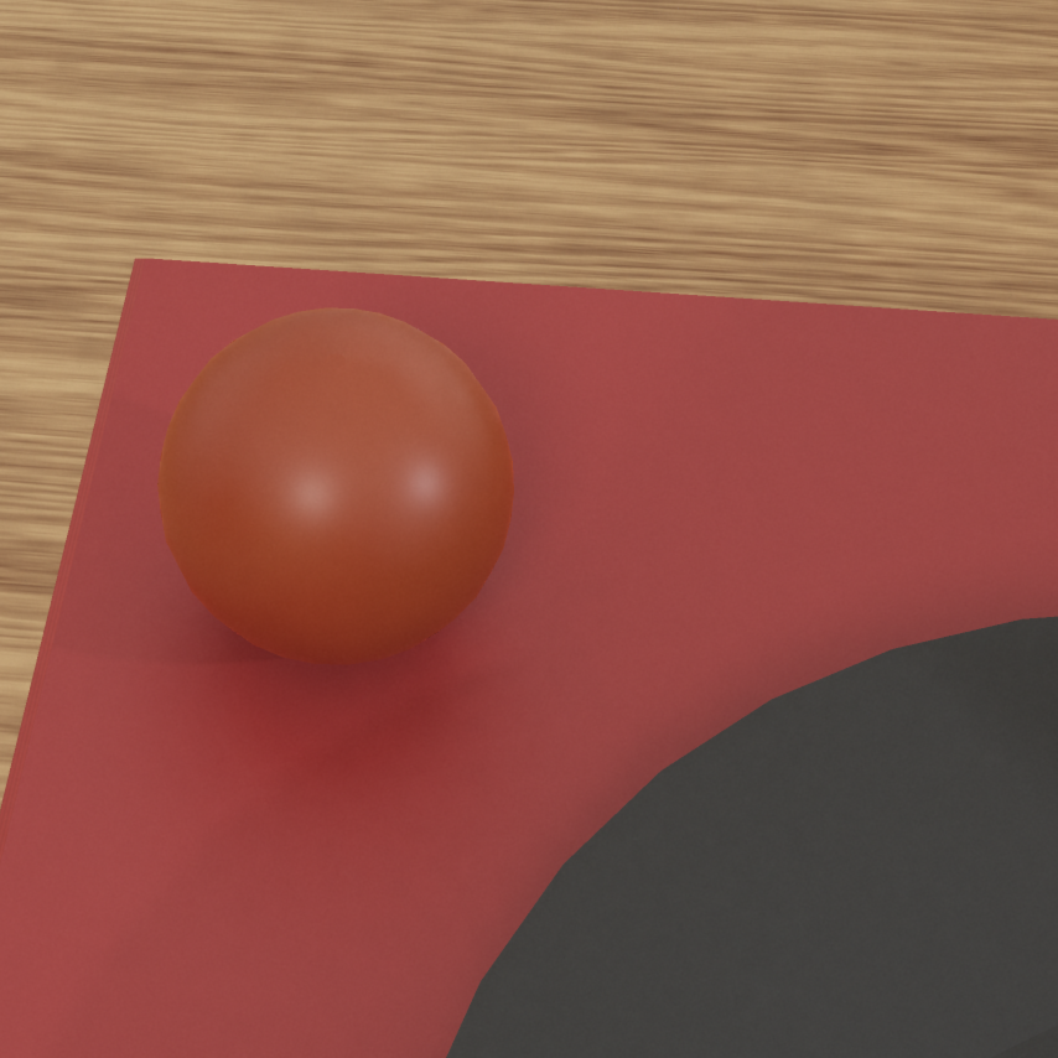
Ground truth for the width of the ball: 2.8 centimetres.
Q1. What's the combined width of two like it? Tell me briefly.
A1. That comes to 5.6 centimetres.

